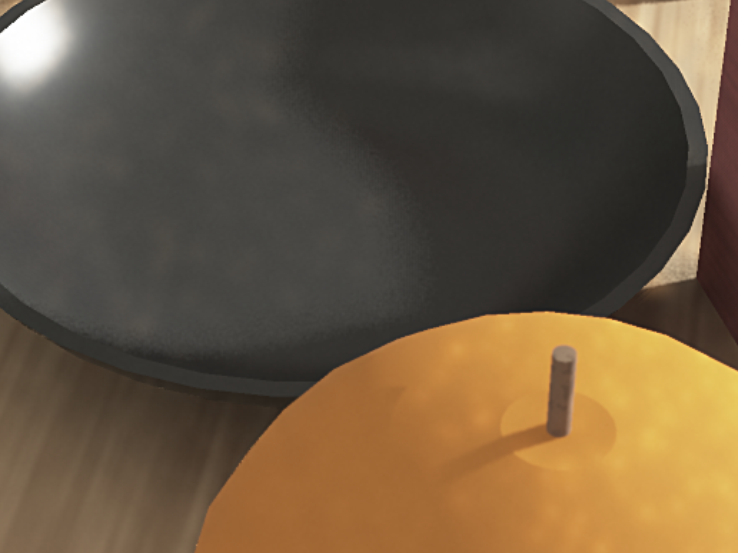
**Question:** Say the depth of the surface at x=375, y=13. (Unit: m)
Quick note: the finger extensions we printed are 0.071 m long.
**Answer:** 0.403

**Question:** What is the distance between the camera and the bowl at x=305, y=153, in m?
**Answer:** 0.386

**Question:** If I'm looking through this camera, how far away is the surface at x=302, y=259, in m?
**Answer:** 0.365

